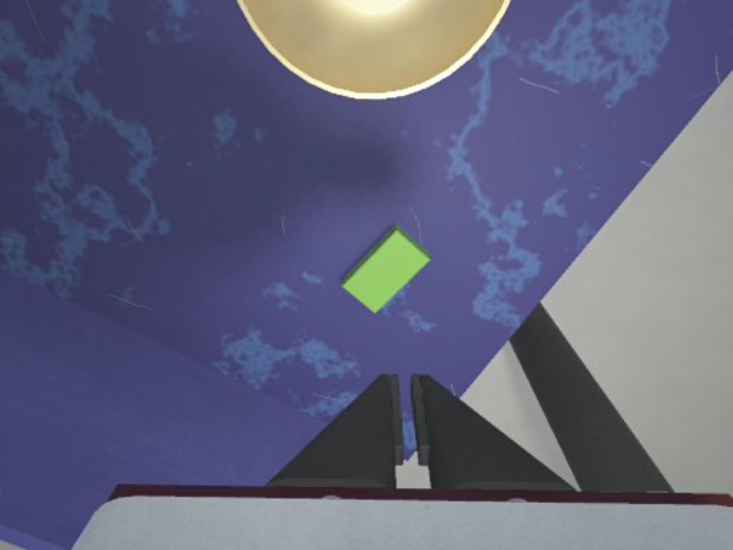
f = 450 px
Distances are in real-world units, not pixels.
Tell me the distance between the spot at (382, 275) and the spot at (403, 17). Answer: 18.6 cm
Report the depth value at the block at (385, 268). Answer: 36.4 cm
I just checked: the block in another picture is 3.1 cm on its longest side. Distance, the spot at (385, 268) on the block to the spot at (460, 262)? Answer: 6.6 cm
